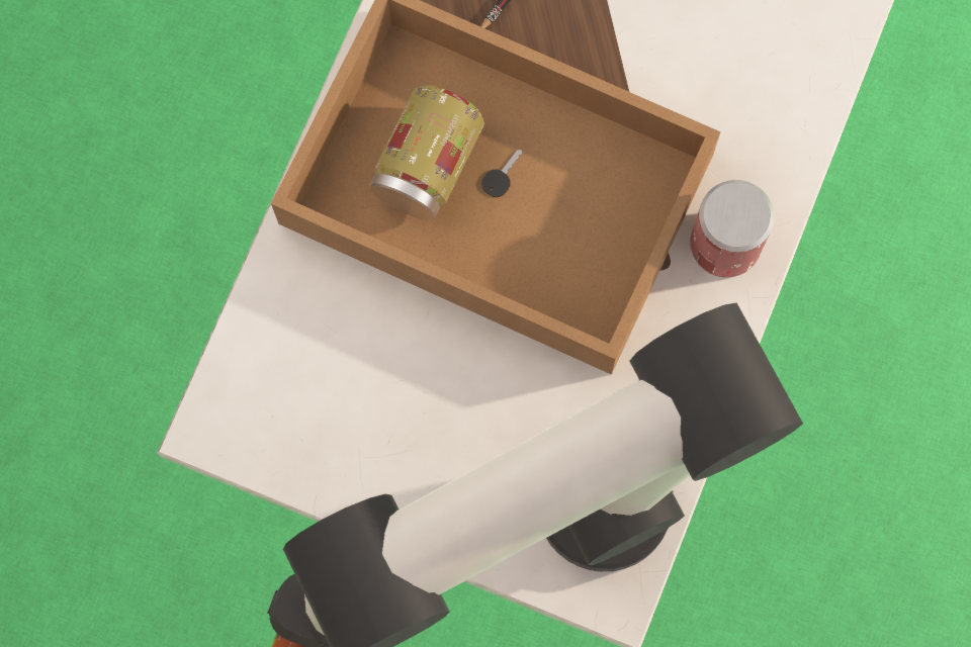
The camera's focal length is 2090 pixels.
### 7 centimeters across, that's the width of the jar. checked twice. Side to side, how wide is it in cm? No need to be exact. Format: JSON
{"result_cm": 7}

